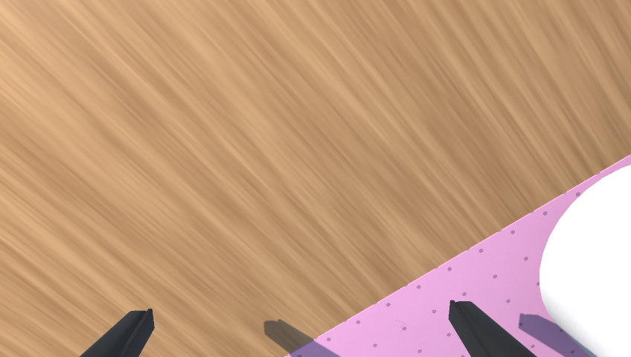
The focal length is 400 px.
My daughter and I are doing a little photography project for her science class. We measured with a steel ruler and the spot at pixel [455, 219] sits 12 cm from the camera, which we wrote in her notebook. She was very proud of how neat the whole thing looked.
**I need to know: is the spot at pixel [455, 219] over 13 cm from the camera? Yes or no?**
no

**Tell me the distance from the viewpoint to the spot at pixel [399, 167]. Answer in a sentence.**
The depth is 11.3 cm.

